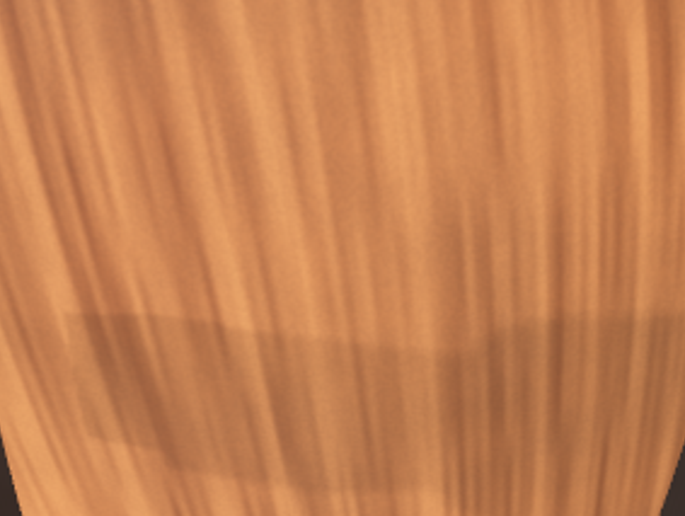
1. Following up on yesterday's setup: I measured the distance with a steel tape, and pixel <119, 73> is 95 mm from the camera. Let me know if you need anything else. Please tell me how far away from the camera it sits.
95 mm
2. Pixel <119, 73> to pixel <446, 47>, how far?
44 mm
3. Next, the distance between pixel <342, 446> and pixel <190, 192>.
51 mm
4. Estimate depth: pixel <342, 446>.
124 mm
